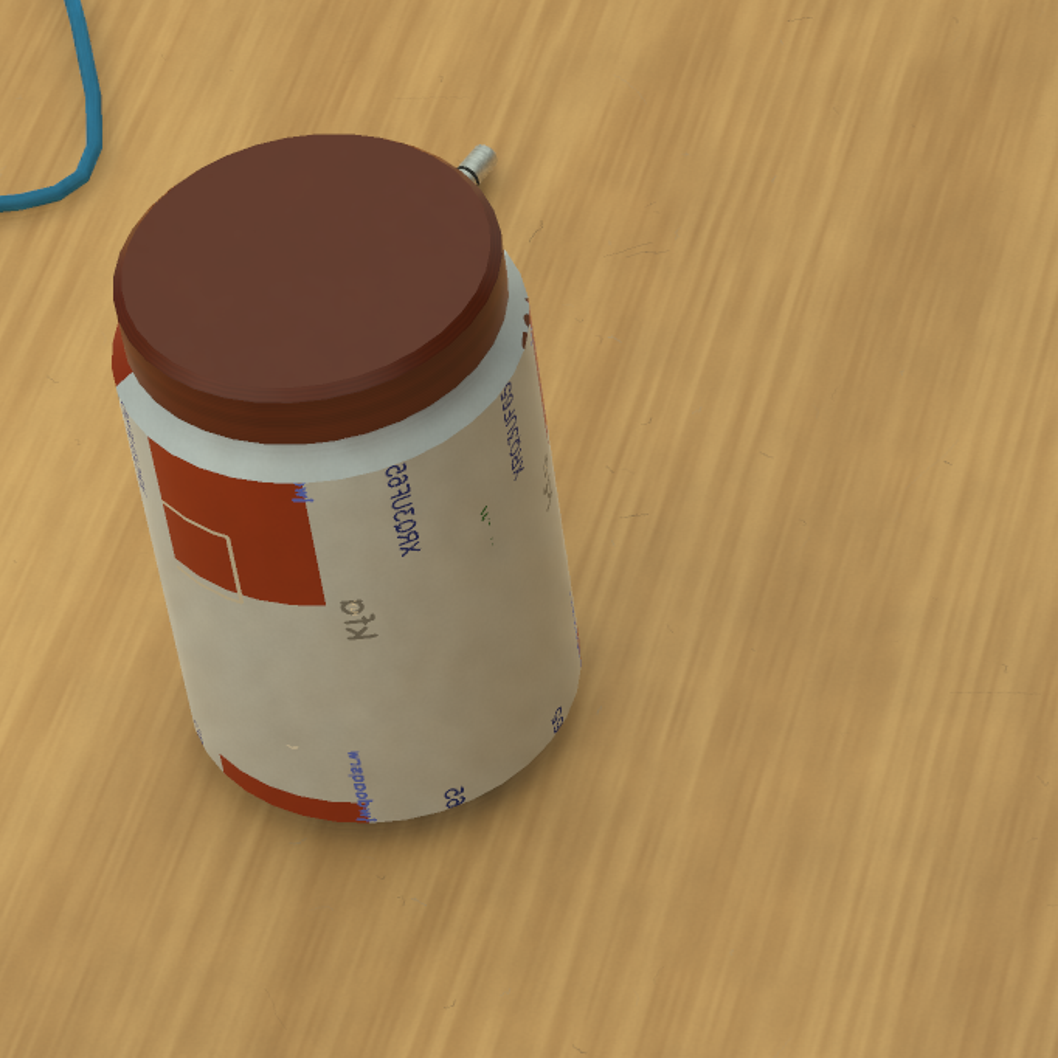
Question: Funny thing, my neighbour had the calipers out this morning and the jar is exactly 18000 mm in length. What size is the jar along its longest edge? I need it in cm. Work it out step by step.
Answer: 18000 mm can't be right, so I'll go by the picture.
Distance from the camera ≈ 98.4 cm
Edges: (275, 140), (430, 813)
Size in pixels = √((430 − 275)² + (813 − 140)²) = 691 px
Focal length ≈ 4980 px
Actual size = distance from the camera × size in pixels ÷ focal length = 98.4 × 691 ÷ 4980 = 13.7 cm
